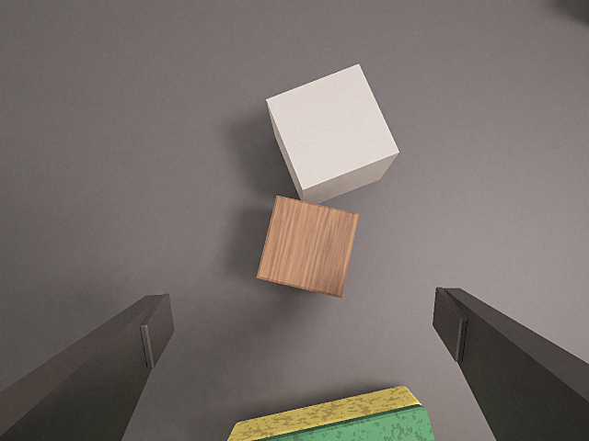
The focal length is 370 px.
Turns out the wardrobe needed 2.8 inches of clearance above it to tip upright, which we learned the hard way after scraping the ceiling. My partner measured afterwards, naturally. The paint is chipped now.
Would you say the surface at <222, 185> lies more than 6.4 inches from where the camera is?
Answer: Yes.
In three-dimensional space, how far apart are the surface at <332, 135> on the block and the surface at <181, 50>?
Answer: 5.2 inches.
